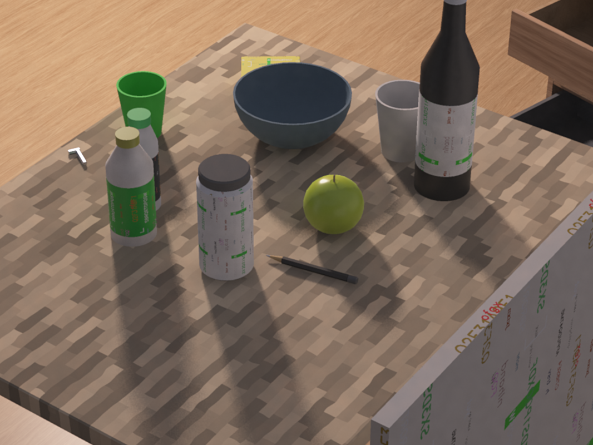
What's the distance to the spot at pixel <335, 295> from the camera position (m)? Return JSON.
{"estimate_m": 2}
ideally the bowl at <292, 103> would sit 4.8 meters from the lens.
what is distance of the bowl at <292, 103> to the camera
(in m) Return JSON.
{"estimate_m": 2.33}
